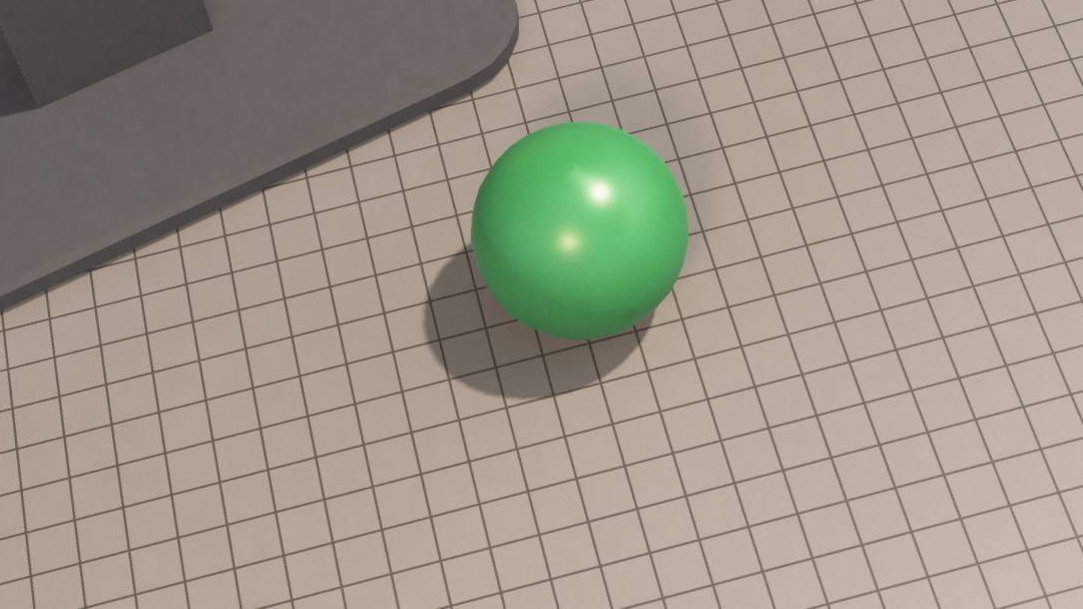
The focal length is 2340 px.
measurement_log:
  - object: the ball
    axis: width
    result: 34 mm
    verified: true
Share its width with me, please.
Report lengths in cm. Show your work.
True size ≈ 3.4 cm (your figure)
So the width is 3.4 cm.
